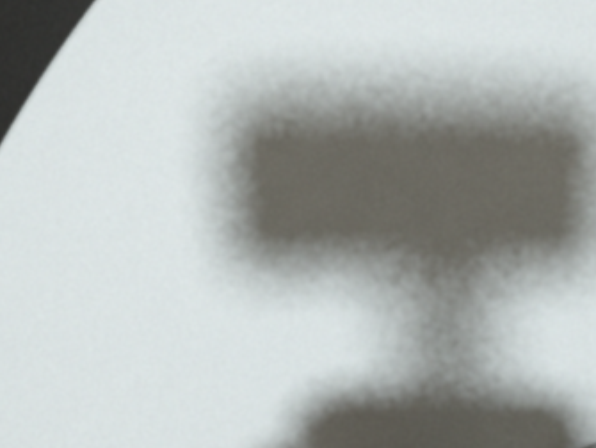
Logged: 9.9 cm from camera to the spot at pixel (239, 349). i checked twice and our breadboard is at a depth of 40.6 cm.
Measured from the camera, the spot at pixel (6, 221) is 10.1 cm away.
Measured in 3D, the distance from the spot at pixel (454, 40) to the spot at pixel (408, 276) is 4 cm.
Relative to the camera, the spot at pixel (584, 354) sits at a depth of 9.1 cm.
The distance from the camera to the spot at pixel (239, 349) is 9.9 cm.
